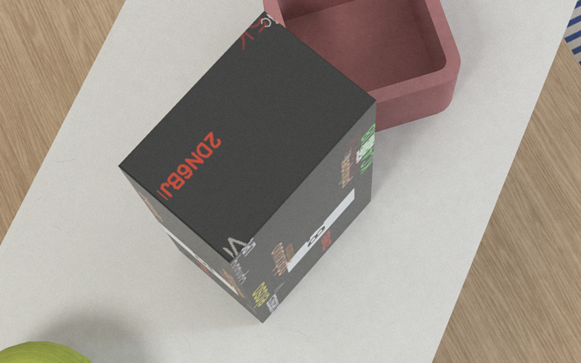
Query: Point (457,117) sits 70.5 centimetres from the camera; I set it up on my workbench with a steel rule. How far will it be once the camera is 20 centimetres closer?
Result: That would be 50.5 centimetres.
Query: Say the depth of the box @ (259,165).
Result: 50.7 centimetres from the camera.
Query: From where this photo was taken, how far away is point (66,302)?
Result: The camera is 68.6 centimetres from point (66,302).
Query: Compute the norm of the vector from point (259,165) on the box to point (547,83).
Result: I get 82 centimetres.
